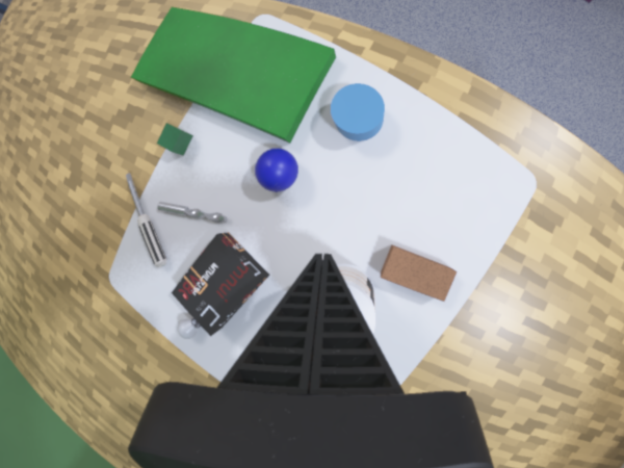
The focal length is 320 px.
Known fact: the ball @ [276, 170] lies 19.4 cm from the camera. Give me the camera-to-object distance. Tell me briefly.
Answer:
The answer is 19.4 cm.
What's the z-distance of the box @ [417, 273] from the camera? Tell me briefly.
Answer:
19.2 cm from the camera.
